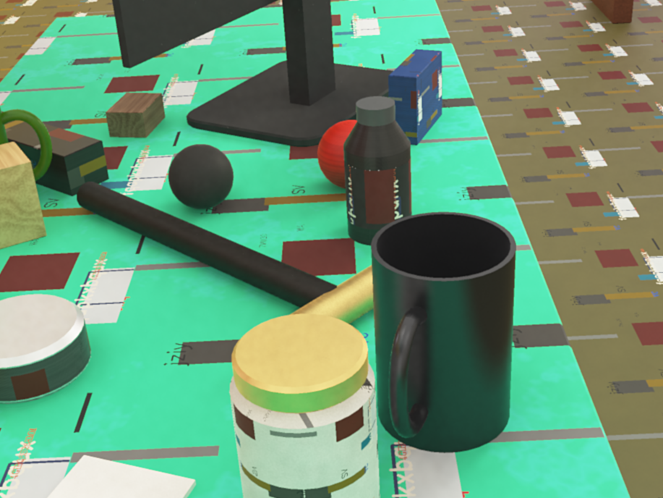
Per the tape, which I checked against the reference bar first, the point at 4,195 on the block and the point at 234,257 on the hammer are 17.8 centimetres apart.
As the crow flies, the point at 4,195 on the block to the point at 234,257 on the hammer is 17.8 centimetres.
